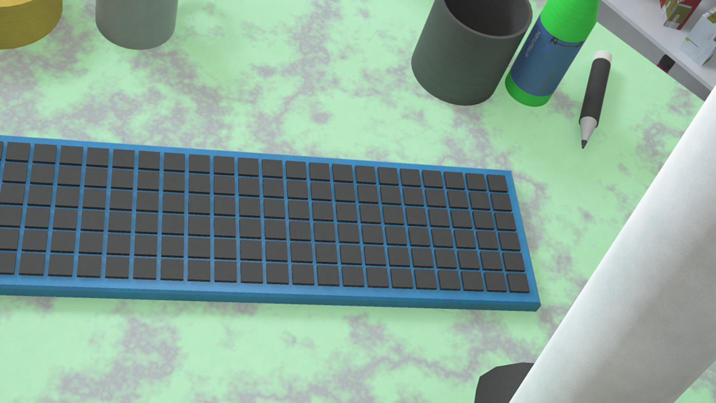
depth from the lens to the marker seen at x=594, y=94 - 88 centimetres
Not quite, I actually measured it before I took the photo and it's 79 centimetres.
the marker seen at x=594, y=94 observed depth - 79 centimetres
